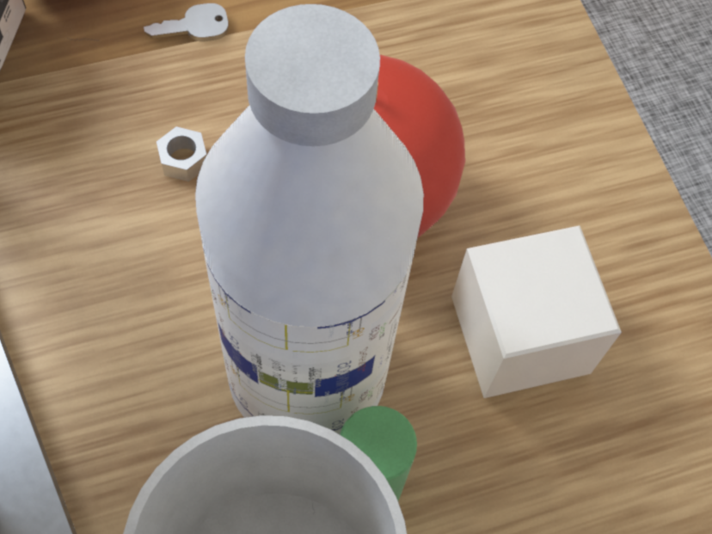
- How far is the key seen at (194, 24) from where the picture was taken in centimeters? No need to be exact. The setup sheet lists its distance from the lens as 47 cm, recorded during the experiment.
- 47 cm
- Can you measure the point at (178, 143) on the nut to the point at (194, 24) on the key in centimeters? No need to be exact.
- About 7 cm
